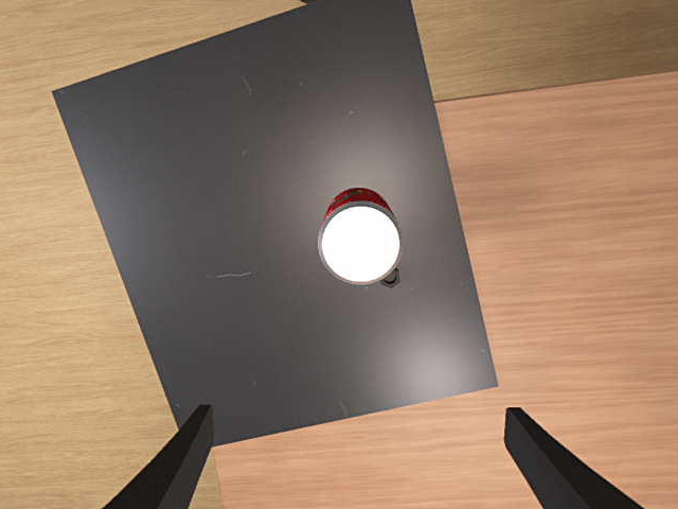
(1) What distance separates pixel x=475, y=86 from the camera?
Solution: 115.9 cm
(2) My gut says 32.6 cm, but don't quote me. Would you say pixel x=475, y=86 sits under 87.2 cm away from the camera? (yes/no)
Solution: no
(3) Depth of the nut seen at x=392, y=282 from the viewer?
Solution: 50.2 cm
